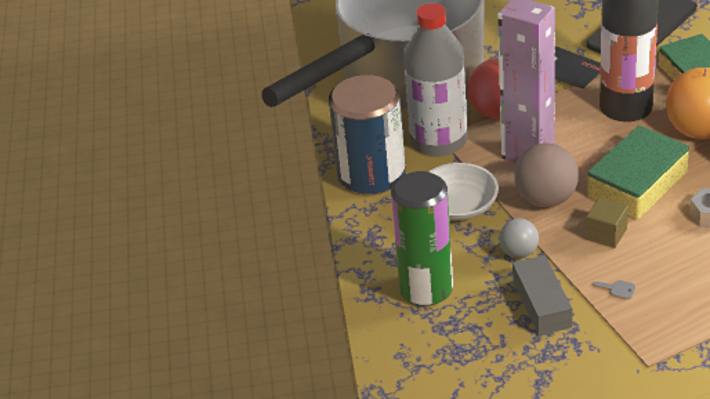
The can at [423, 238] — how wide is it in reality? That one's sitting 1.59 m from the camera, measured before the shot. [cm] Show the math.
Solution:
Distance = 159.0 cm (as stated)
Edges: (395, 240), (450, 235)
Size in the image = √((450 − 395)² + (240 − 235)²) = 55 px
Focal length ≈ 1530 px
Real size = distance × size in the image / focal length = 159.0 × 55 / 1530 = 5.7 cm
